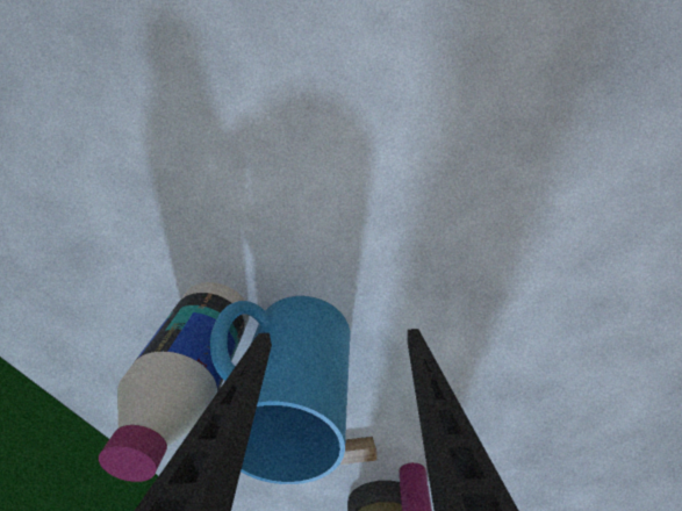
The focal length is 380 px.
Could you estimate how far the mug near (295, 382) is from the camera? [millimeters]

232

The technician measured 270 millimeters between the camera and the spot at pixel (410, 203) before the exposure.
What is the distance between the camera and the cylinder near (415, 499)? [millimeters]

375

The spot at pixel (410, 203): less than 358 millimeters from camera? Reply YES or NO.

YES.

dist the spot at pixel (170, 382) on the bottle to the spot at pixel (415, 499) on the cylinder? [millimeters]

286

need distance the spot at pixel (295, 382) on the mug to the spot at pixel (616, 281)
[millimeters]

258

